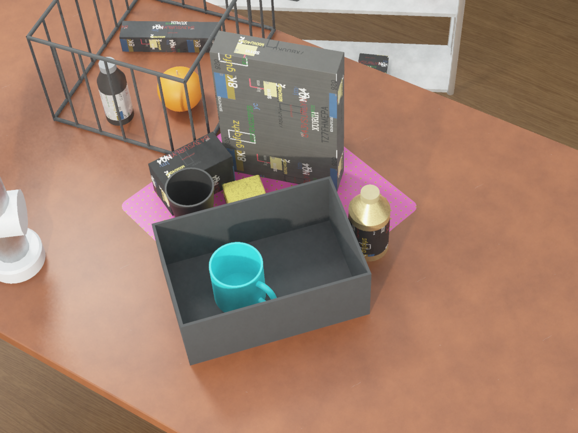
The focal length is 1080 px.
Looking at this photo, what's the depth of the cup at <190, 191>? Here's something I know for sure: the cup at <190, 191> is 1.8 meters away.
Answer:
1.8 meters
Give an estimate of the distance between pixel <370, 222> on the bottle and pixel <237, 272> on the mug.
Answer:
0.24 meters
